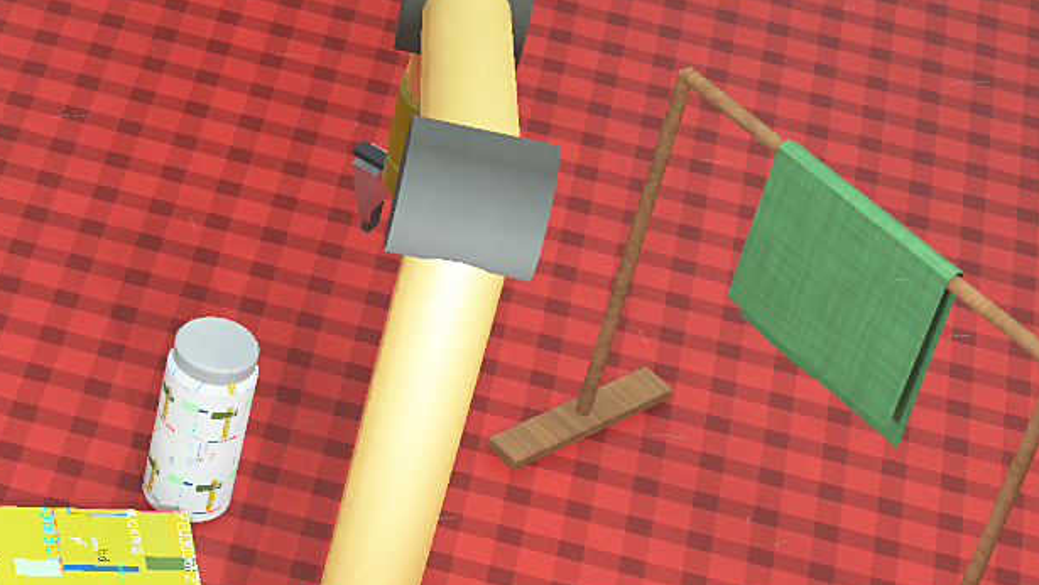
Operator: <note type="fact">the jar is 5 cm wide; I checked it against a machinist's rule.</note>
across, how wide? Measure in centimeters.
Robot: 5 cm
